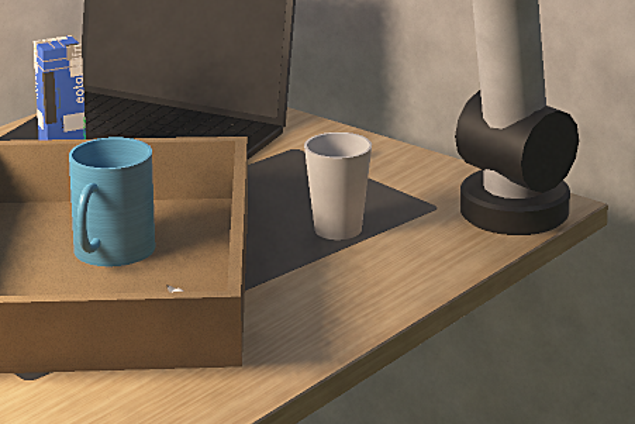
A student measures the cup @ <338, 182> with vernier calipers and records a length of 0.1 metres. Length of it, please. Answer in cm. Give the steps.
Physical size ≈ 10.0 cm (from the question)
So the length is 10.0 cm.
